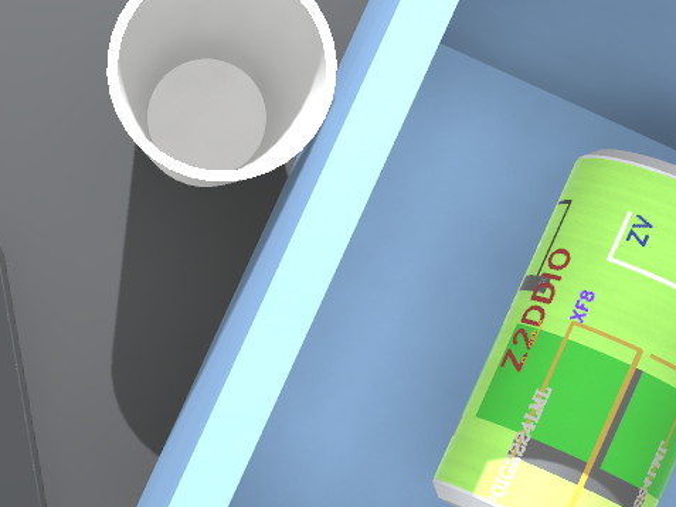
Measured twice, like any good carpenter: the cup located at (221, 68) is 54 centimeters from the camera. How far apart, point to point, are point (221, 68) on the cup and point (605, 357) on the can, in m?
~0.135 meters
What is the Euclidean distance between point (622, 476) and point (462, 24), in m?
~0.126 meters
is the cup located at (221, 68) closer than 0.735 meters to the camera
yes
